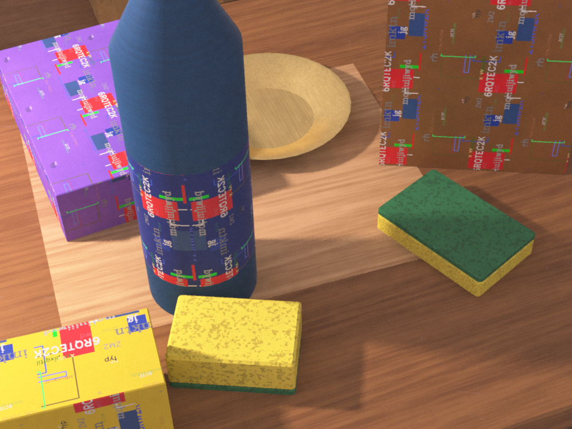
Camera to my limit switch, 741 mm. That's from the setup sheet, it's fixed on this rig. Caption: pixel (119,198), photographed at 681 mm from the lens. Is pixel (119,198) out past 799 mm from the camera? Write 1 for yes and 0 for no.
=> 0
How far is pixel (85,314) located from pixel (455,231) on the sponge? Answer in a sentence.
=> As the crow flies, pixel (455,231) on the sponge to pixel (85,314) is 241 mm.
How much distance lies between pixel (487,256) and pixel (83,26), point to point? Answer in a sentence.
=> A straight line from pixel (487,256) to pixel (83,26) would be 1459 mm long.
